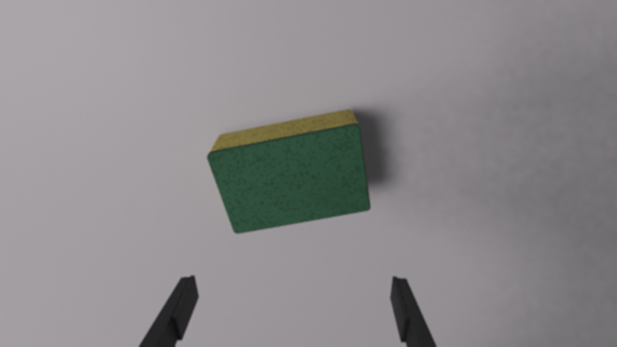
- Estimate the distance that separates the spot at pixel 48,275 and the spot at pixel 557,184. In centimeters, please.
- About 45.4cm
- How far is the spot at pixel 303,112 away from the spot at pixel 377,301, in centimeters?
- About 20.6cm
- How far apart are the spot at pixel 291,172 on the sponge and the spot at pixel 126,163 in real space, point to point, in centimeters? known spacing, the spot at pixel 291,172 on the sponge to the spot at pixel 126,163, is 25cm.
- 25cm
